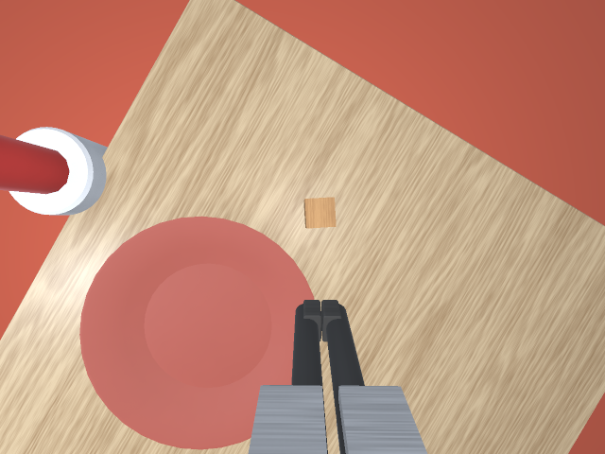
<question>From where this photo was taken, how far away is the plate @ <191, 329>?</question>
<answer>267 millimetres</answer>
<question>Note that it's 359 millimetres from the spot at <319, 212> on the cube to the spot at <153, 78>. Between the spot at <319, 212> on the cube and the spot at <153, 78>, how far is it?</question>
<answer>359 millimetres</answer>
